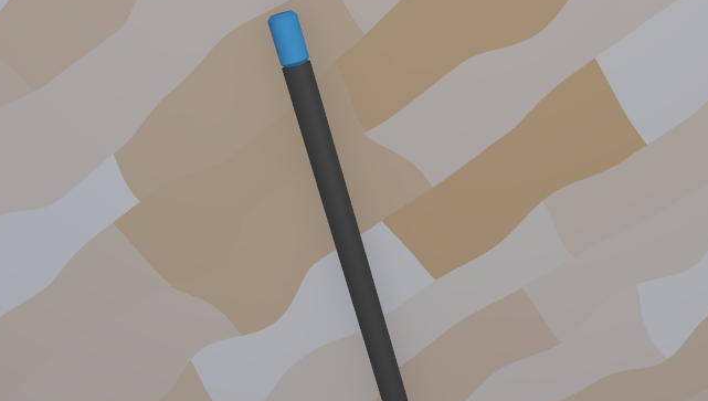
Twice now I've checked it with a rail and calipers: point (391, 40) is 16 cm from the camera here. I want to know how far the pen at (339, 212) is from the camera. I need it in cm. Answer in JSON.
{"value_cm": 16.6}
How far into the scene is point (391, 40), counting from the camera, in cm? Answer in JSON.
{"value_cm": 16}
